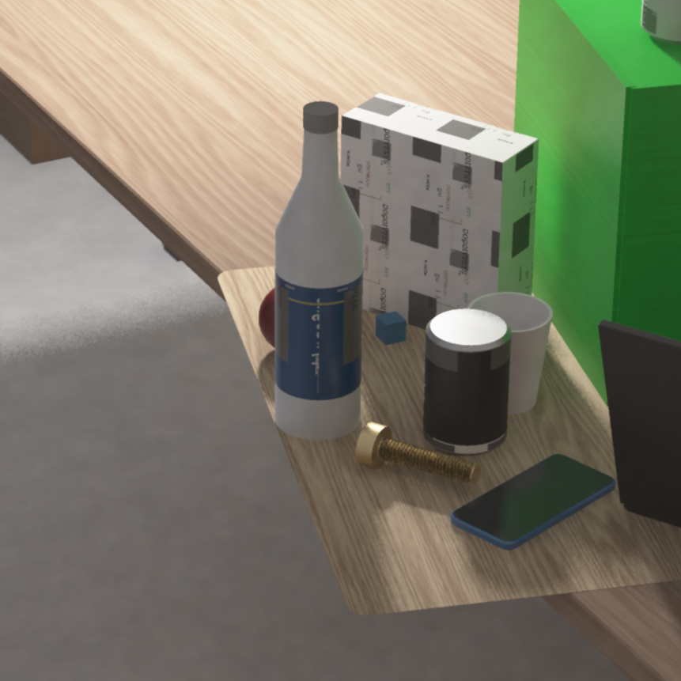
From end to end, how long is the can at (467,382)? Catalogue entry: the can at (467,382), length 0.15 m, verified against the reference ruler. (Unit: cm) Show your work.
Actual size ≈ 15.0 cm (your figure)
No estimate is needed, so the answer is 15.0 cm.
